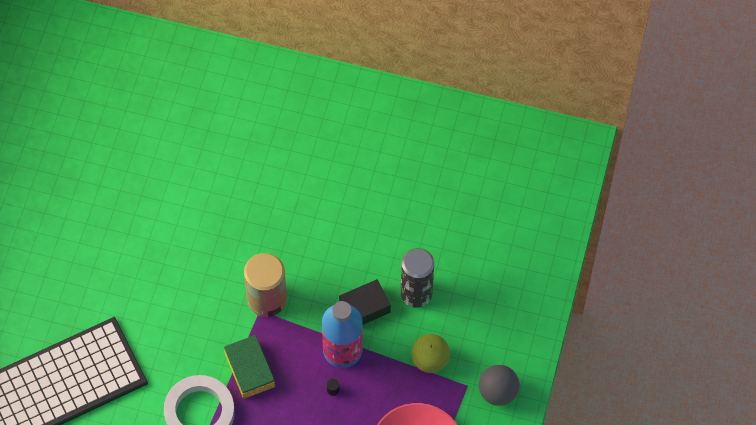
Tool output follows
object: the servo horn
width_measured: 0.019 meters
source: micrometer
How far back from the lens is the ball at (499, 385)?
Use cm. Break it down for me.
Physical size: about 6.5 cm
Opposite edges: (484, 370), (513, 399)
Apparent size = sqrt((513 - 484)^2 + (399 - 370)^2) = 41 px
Focal length: about 2360 px
Depth = focal length * physical size / apparent size = 2360 * 6.5 / 41 = 374.1 cm
